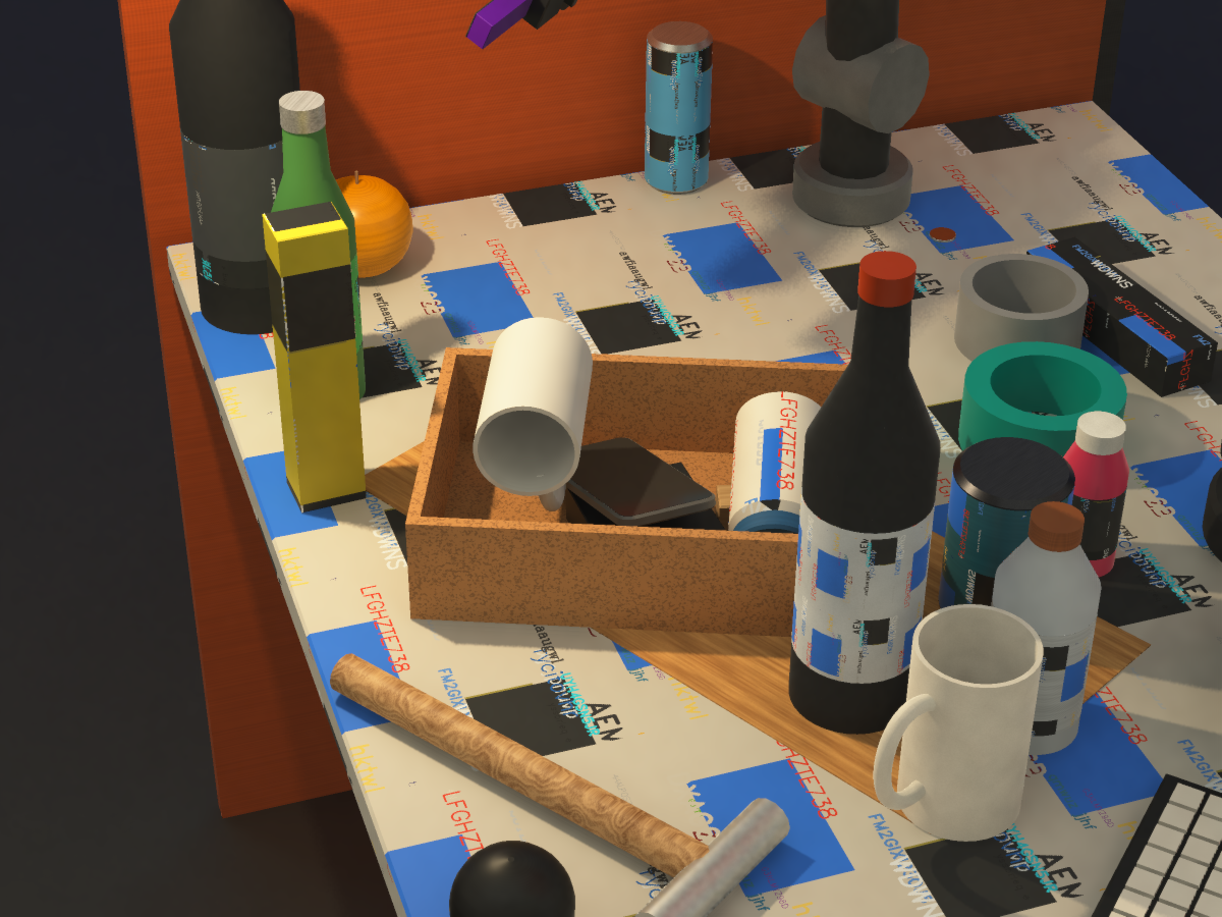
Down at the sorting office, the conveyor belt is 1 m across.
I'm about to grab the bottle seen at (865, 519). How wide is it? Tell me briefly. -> Roughly 0.07 m.
